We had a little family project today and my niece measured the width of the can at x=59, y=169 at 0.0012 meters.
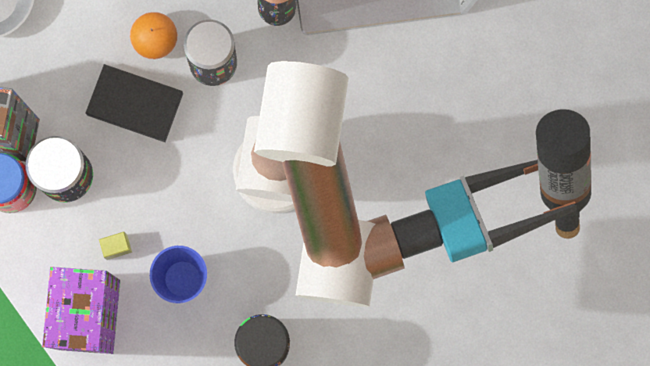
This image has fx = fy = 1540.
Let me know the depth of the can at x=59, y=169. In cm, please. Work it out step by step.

0.0012 meters can't be right, so I'll go by the picture.
True size ~ 7.1 cm
Edges: (40, 189), (79, 149)
Size in pixels = sqrt((79 - 40)**2 + (189 - 149)**2) = 56 px
Depth = focal length * true size / size in pixels = 1540 * 7.1 / 56 = 195.2 cm
